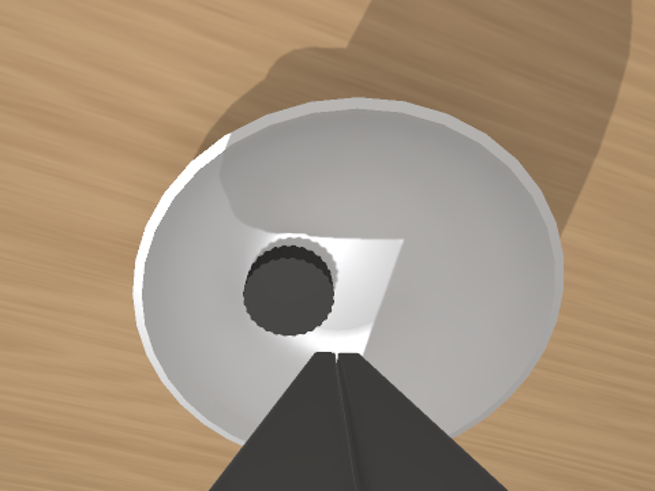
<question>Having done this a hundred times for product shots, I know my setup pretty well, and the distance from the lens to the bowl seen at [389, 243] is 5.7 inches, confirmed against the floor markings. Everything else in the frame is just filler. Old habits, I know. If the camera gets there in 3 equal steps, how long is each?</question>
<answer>1.9 inches</answer>
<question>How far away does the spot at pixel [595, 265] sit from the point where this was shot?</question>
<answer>6.2 inches</answer>
